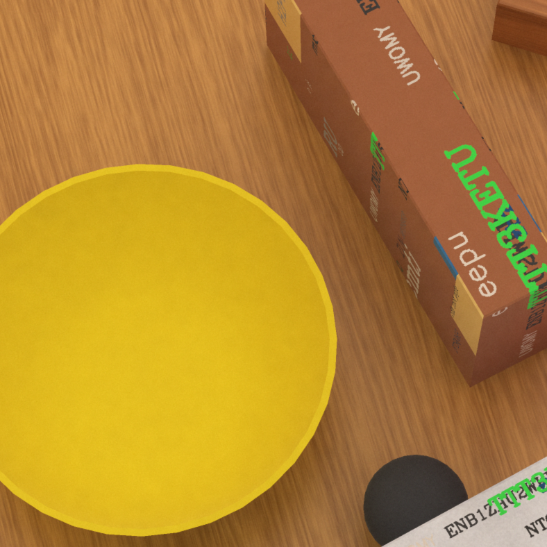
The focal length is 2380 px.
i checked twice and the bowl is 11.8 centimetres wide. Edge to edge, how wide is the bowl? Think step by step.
True size: about 11.8 cm (as stated)
There's nothing to calculate: the width is 11.8 cm.
